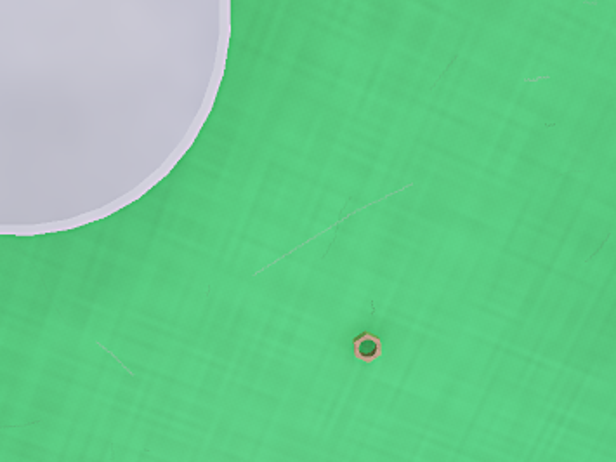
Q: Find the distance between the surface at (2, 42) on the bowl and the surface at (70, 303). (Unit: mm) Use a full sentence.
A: Between the surface at (2, 42) on the bowl and the surface at (70, 303), the distance is 90 mm.
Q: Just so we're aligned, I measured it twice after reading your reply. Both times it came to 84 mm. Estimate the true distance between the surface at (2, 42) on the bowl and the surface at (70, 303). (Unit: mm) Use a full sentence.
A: The segment joining the surface at (2, 42) on the bowl and the surface at (70, 303) has a length of 84 mm.
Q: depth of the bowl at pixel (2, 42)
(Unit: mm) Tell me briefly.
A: The depth of the bowl at pixel (2, 42) is 227 mm.
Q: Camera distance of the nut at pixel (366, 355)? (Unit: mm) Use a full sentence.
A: Along the camera's viewing axis, the nut at pixel (366, 355) is 245 mm out.
